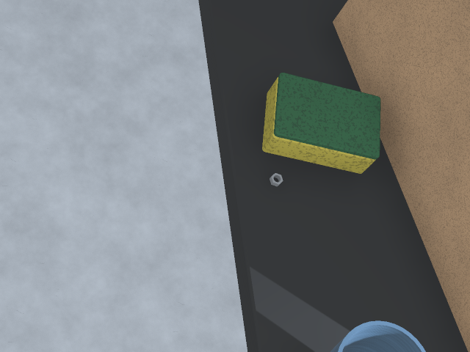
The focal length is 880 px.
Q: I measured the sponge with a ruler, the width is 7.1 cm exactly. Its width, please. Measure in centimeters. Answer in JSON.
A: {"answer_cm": 7.1}
